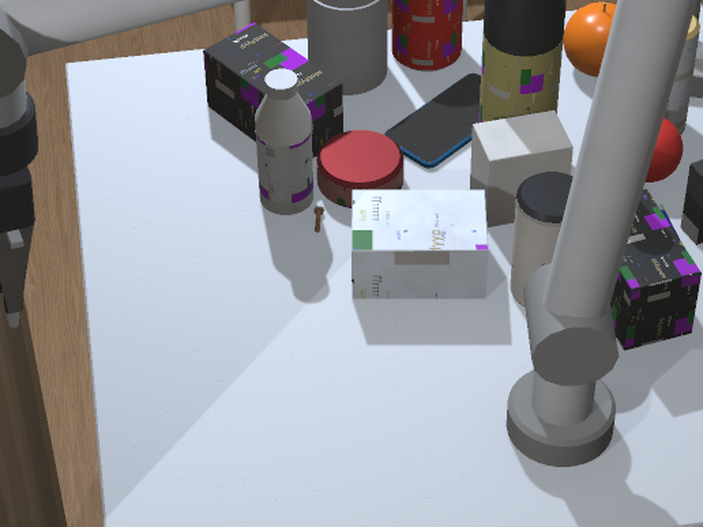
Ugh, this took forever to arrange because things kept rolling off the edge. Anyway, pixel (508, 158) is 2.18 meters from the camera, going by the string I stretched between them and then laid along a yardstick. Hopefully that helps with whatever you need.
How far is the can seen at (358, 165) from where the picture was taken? around 2.27 meters
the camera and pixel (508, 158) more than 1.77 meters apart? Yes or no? yes
